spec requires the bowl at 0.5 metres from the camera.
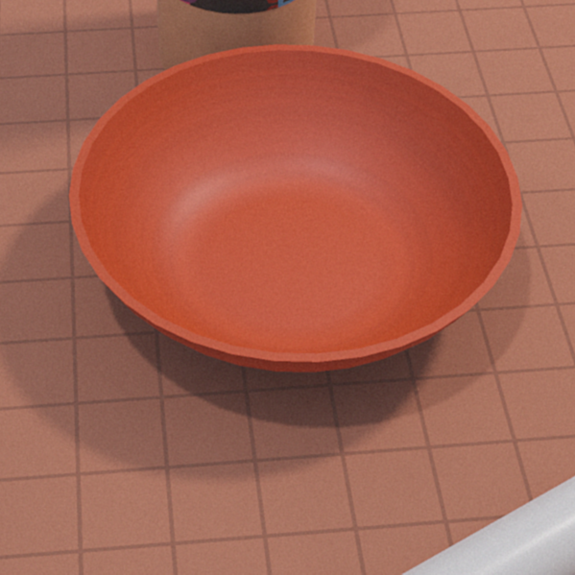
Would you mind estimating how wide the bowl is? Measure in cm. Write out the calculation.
Depth ≈ 45.0 cm
Edge pixels: (70, 208), (521, 208)
Apparent size = 521 - 70 = 451 px
Focal length ≈ 1450 px
True size = depth · apparent size / focal length = 45.0 · 451 / 1450 = 14.0 cm
